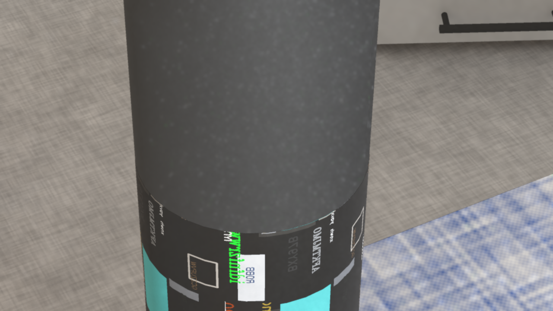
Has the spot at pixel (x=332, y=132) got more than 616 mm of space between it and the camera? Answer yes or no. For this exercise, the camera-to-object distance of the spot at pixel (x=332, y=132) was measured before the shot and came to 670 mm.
Yes.
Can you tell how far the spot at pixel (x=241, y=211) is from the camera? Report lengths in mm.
The spot at pixel (x=241, y=211) is at a depth of 685 mm.
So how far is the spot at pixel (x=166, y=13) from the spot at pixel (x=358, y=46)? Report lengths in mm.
Going straight from the spot at pixel (x=166, y=13) to the spot at pixel (x=358, y=46) covers 87 mm.
